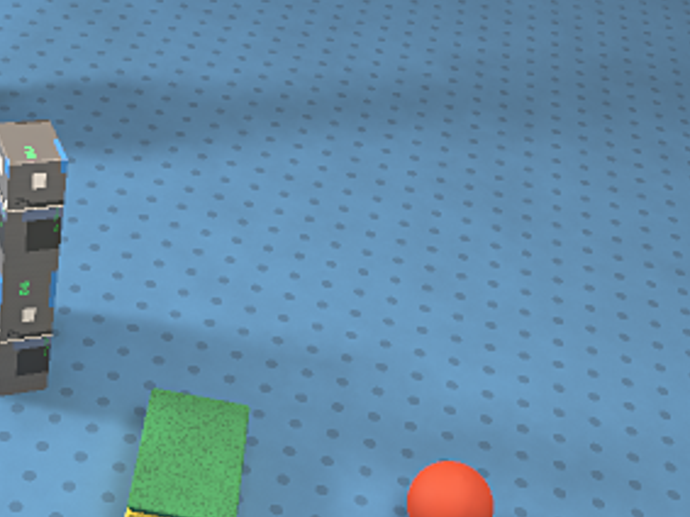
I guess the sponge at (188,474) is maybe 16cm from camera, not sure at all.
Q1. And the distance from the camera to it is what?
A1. 83cm

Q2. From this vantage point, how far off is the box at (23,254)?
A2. 82cm

